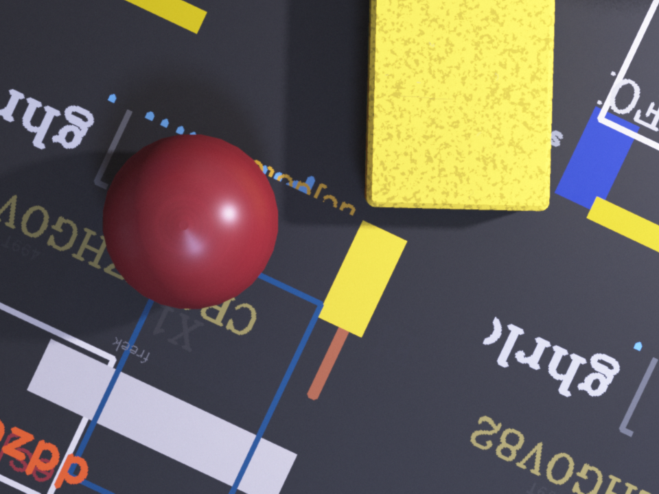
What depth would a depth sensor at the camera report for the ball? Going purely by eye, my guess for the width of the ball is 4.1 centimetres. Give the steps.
Physical span ≈ 6.5 cm
Opposite edges: (103, 221), (277, 221)
Apparent span = 277 − 103 = 174 px
Focal length ≈ 1560 px
Depth = focal length × physical span ÷ apparent span = 1560 × 6.5 ÷ 174 = 58.3 cm
